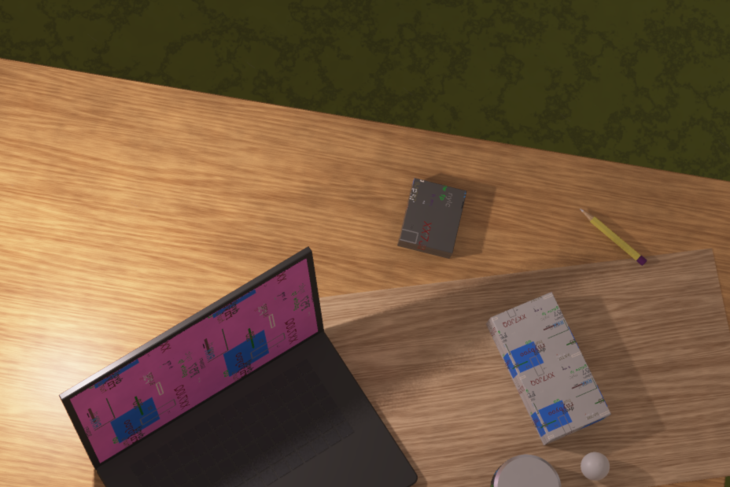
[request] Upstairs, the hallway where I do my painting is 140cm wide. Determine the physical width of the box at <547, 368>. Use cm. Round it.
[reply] About 9cm across.
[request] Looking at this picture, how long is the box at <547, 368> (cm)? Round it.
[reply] I'd put the box at <547, 368> at 17cm.
